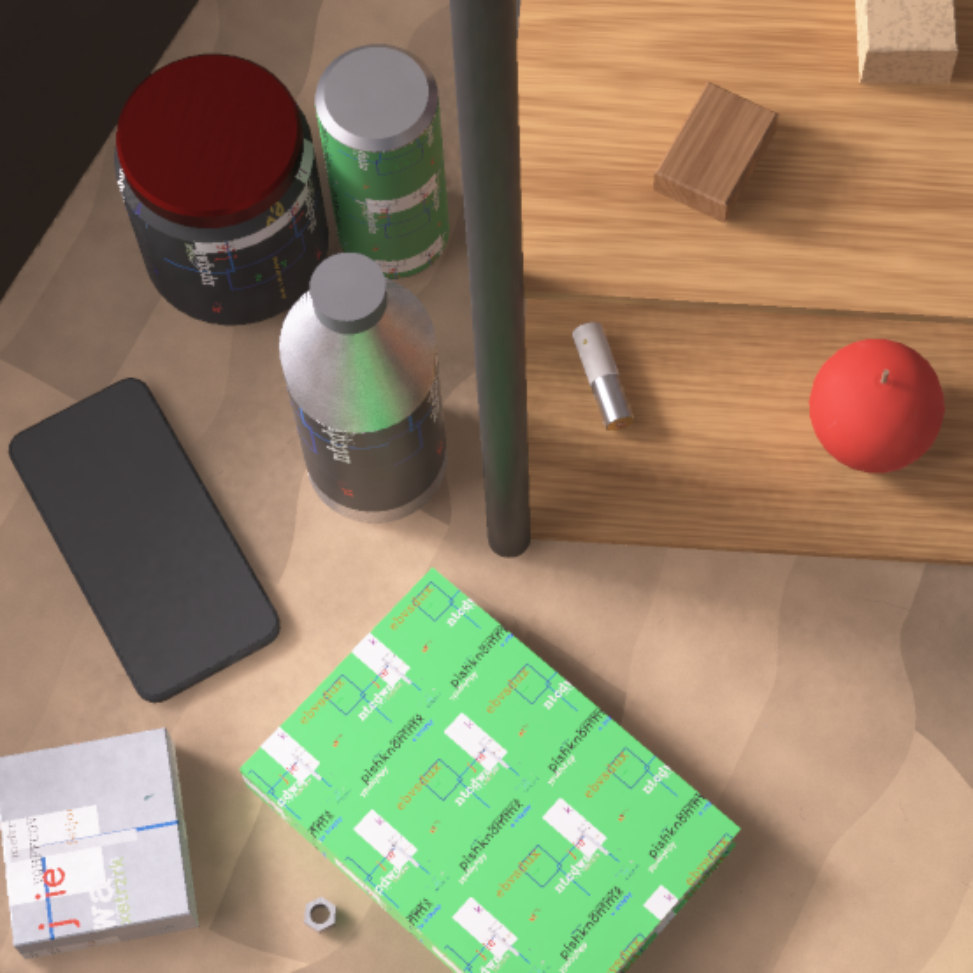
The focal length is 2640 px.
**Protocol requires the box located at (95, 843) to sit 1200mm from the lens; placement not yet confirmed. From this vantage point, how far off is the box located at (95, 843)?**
1115mm

